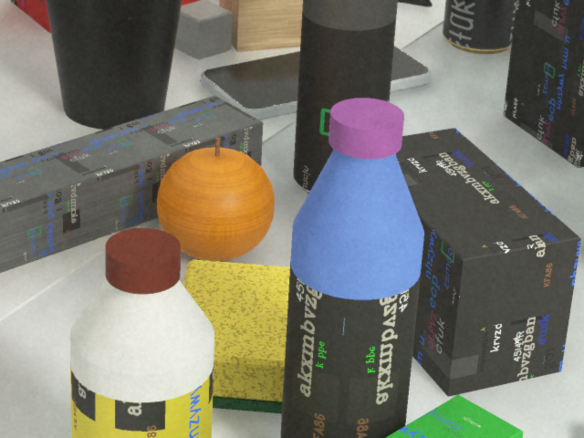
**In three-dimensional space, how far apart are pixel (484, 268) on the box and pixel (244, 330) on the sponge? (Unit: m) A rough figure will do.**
My estimate is 0.12m.

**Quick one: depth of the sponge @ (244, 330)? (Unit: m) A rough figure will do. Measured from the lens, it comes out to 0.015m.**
It looks closer to 0.83m, so I'd double-check that 0.015m.

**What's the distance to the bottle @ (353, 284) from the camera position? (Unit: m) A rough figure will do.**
About 0.71m.

